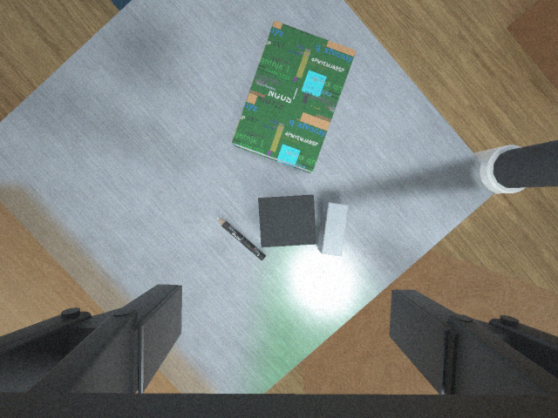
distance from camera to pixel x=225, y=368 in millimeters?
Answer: 510 millimeters.
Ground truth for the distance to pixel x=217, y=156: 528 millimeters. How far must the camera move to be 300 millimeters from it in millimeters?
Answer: 228 millimeters.
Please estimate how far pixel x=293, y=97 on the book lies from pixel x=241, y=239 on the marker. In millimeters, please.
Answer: 295 millimeters.
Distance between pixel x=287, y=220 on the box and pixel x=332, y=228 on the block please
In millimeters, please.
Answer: 101 millimeters.
